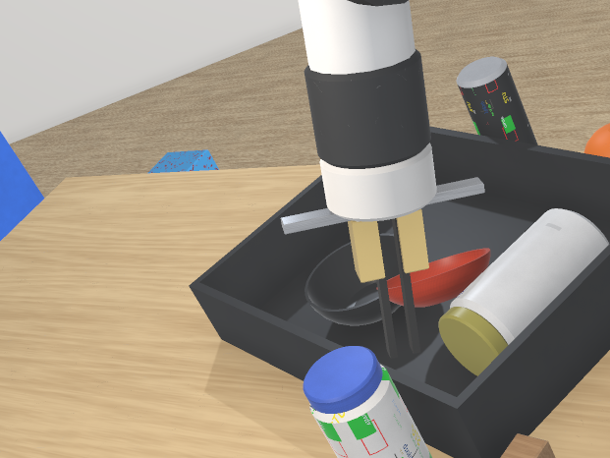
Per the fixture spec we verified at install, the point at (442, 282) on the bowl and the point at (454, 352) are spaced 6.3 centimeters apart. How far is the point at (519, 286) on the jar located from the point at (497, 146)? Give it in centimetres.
23.6
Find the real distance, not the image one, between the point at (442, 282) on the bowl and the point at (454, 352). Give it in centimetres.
6.3
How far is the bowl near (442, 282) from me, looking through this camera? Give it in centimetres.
95.3
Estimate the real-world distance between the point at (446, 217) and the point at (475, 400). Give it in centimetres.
37
